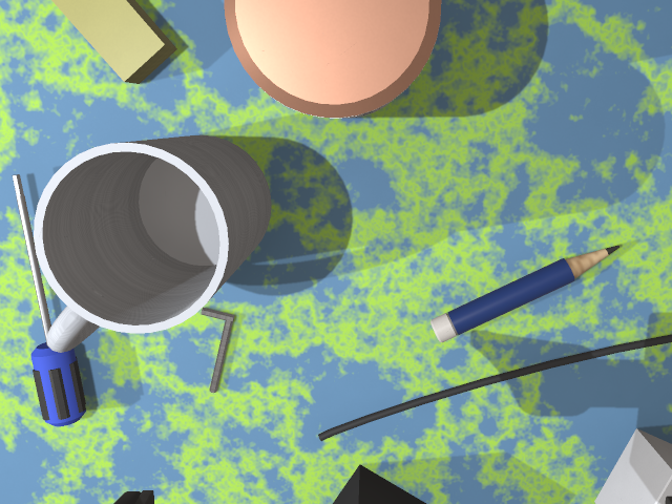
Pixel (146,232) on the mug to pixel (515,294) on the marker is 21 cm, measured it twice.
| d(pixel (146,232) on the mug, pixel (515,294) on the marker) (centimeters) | 21 |
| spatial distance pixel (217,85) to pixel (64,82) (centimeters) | 8 |
